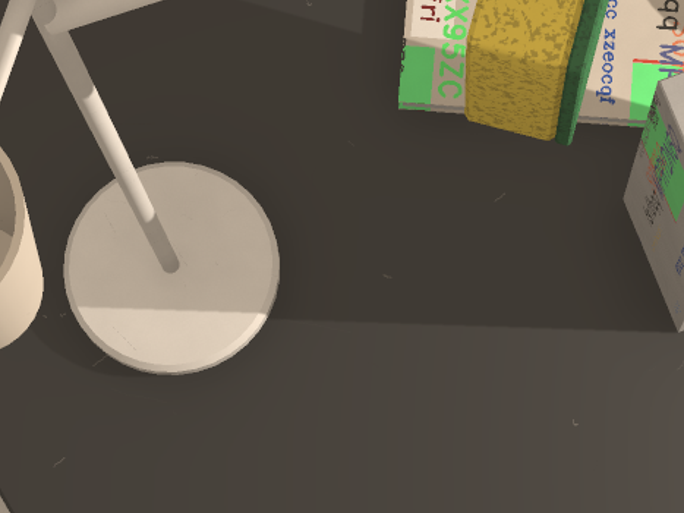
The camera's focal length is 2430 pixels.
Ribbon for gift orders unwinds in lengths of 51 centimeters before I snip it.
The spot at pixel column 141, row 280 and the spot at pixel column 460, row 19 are 20.4 centimeters apart.
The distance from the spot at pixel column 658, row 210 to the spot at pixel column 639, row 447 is 12.8 centimeters.
